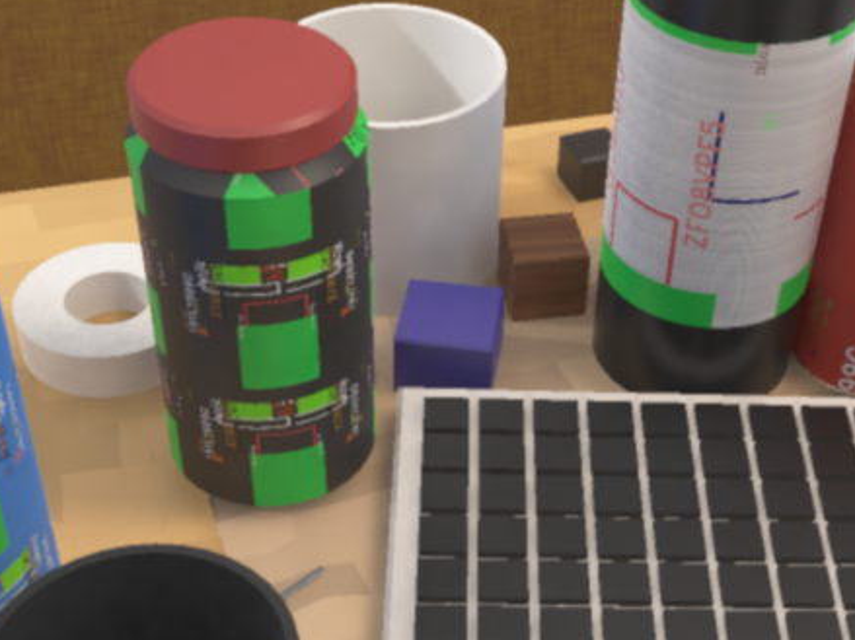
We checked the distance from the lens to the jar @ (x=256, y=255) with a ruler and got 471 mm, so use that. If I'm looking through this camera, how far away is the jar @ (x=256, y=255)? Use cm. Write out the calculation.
Distance ≈ 47.1 cm (given)
So the depth is 47.1 cm.
